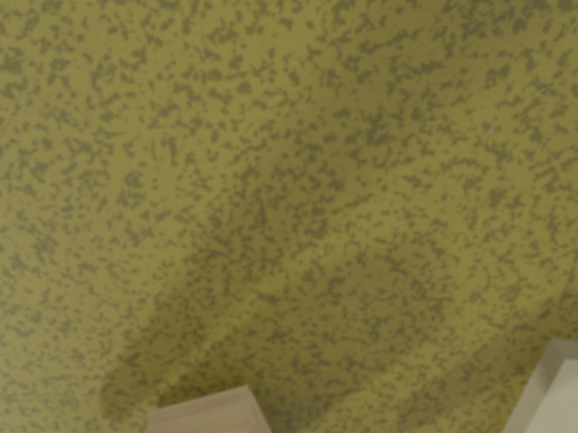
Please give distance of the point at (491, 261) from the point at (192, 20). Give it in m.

0.066

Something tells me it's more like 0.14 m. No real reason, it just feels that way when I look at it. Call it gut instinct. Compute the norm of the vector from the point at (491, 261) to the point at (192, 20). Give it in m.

0.066

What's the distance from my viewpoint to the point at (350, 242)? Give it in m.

0.105

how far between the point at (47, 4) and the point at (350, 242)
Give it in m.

0.061

